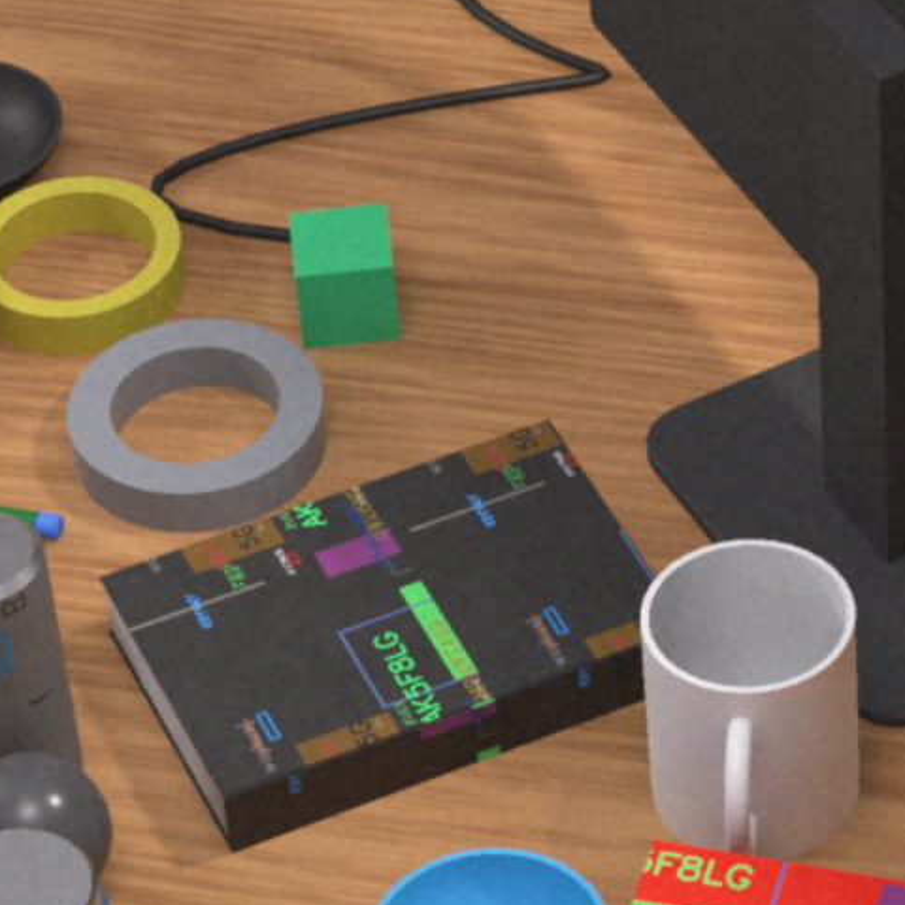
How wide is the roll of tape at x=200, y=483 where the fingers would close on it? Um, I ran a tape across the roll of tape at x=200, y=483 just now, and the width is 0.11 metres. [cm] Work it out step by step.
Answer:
Actual size ≈ 11.0 cm (given)
So the width is 11.0 cm.
